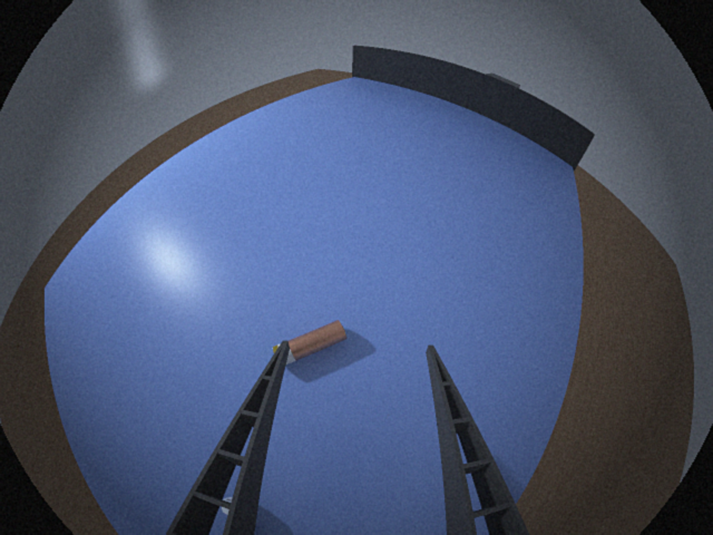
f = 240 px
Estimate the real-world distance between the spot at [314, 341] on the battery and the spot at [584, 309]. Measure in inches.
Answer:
They're about 79.4 in apart.
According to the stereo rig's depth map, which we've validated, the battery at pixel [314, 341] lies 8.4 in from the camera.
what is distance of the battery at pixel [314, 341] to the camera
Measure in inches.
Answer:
8.4 in, as you mentioned.
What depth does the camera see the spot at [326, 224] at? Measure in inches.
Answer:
12.5 in.
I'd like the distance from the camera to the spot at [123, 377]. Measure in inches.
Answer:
The depth is 7.2 in.
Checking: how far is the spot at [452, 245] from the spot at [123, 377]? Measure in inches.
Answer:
18.8 in
